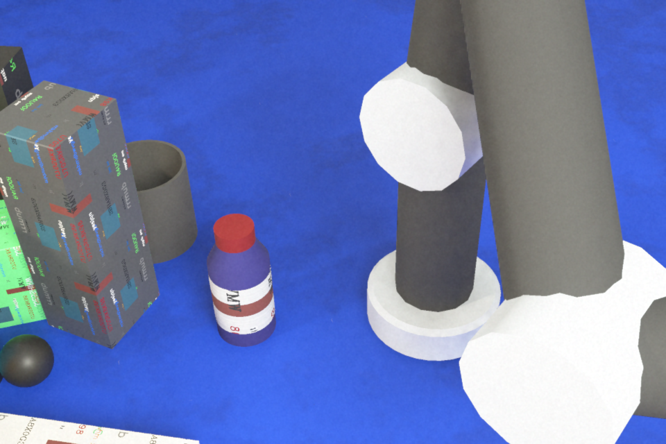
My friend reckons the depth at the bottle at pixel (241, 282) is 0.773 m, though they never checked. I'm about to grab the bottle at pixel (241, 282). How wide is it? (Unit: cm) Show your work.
Depth ~ 63.1 cm
Edge pixels: (209, 283), (271, 276)
Apparent span = sqrt((271 - 209)**2 + (283 - 276)**2) = 62 px
Focal length ~ 830 px
Actual span = depth * apparent span / focal length = 63.1 * 62 / 830 = 4.7 cm
